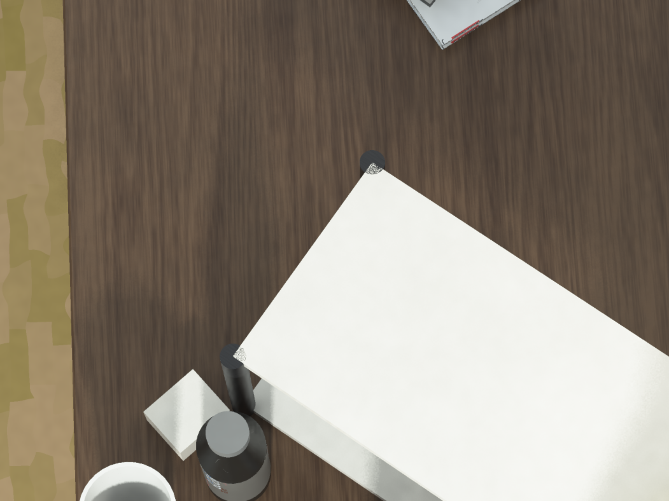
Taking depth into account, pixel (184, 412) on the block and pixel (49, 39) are 0.9 meters apart.
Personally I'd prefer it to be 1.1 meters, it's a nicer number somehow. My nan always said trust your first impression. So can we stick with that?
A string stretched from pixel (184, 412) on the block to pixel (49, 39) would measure 0.9 meters.
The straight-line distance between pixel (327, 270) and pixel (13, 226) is 0.9 meters.
